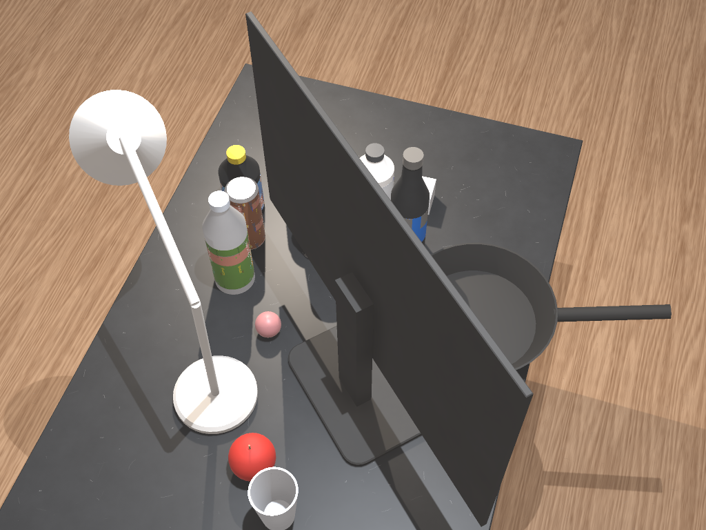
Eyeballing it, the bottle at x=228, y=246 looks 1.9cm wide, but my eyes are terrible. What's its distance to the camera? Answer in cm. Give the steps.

Physical span ~ 6.3 cm
Endpoints: (207, 246), (248, 238)
Span in pixels = sqrt((248 - 207)**2 + (246 - 238)**2) = 42 px
Focal length ~ 900 px
Distance from the camera = focal length * physical span / span in pixels = 900 * 6.3 / 42 = 135.0 cm
